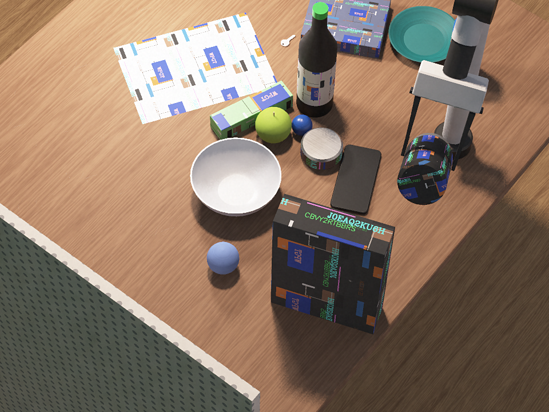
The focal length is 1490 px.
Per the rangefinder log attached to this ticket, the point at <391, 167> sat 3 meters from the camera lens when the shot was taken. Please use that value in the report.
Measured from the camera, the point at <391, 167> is 3 meters away.
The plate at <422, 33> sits 3.2 meters from the camera.
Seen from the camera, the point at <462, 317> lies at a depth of 3.7 meters.
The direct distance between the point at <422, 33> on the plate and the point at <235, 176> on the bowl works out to 0.5 meters.
